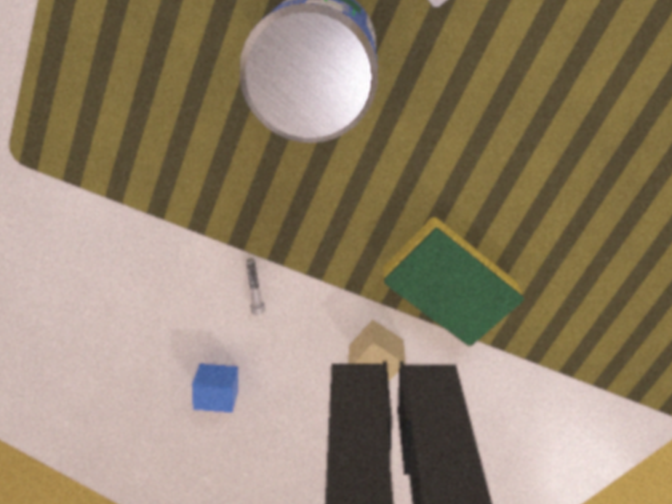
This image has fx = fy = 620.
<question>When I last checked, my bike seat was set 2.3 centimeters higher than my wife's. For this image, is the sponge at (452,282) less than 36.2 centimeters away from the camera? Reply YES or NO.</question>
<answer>NO</answer>
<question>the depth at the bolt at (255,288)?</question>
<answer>about 50.6 centimeters</answer>
